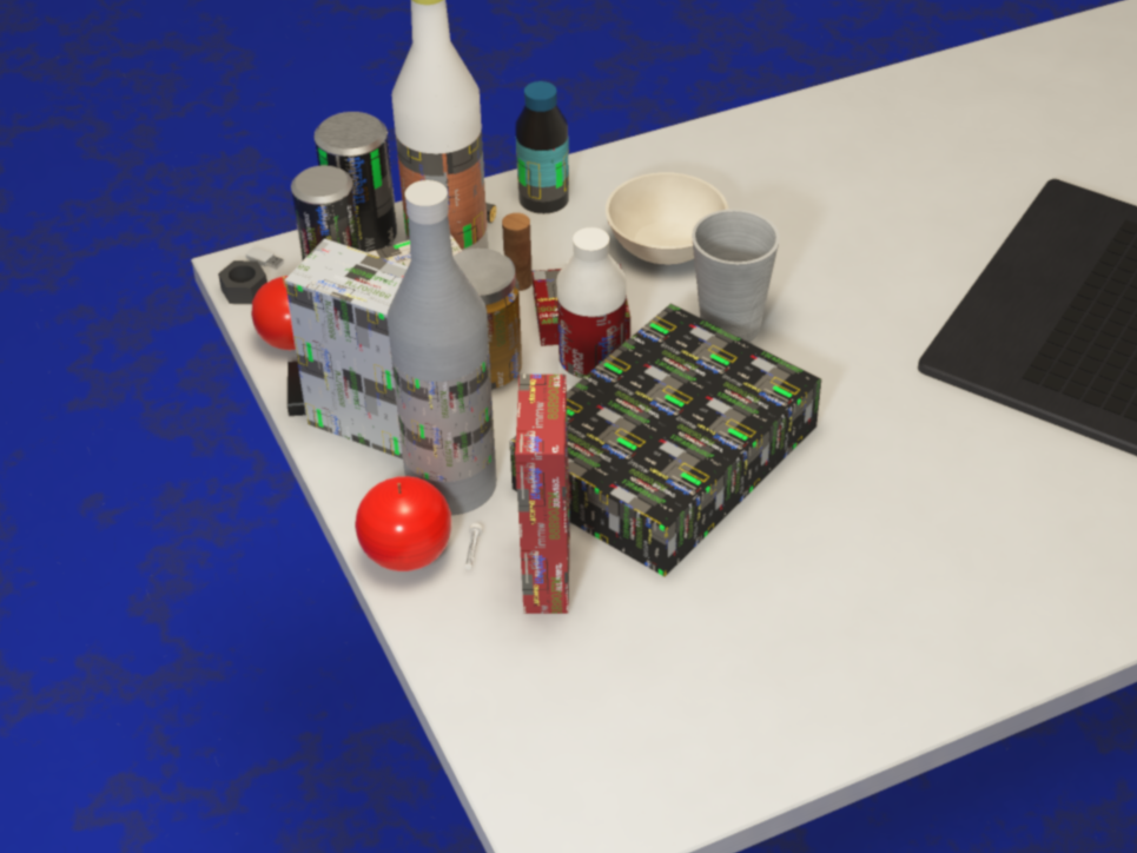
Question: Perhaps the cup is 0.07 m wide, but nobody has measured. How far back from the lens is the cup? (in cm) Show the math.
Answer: Physical size ≈ 6.7 cm
Opposite edges: (695, 264), (770, 280)
Size in pixels = √((770 − 695)² + (280 − 264)²) = 77 px
Focal length ≈ 1890 px
Distance = focal length × physical size ÷ size in pixels = 1890 × 6.7 ÷ 77 = 164.5 cm
